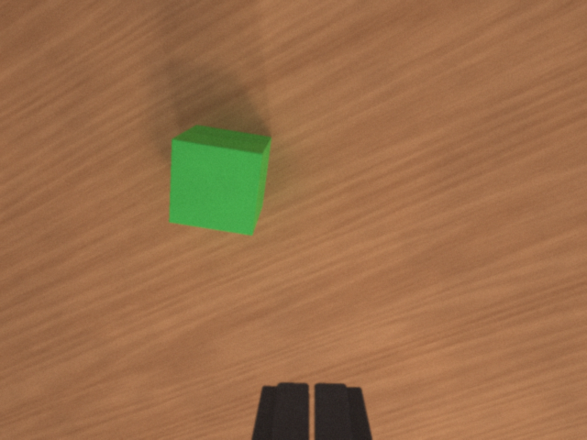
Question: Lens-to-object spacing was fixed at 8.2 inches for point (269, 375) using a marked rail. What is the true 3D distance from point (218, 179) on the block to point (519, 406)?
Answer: 7.7 inches

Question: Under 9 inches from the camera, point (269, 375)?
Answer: yes

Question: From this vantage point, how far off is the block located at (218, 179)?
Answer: 5.4 inches

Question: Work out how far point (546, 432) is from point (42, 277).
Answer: 10.8 inches

